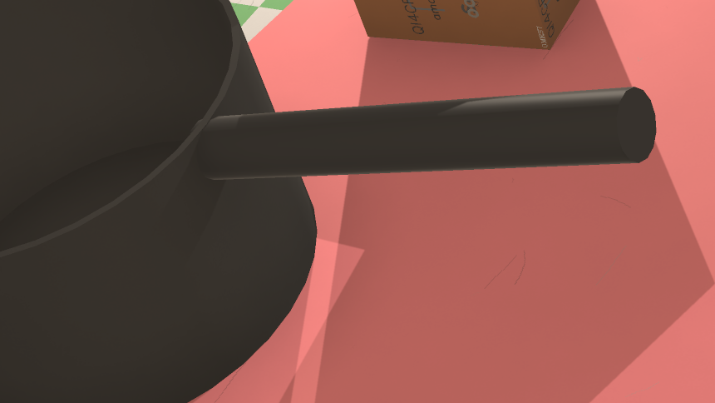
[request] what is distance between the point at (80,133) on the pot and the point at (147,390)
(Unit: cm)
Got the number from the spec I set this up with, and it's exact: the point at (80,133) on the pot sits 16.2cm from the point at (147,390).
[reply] 16.2cm, as you mentioned.
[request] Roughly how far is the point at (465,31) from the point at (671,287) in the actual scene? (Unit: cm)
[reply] I get 17.9cm.
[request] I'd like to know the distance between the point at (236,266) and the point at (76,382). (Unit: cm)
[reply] 7cm
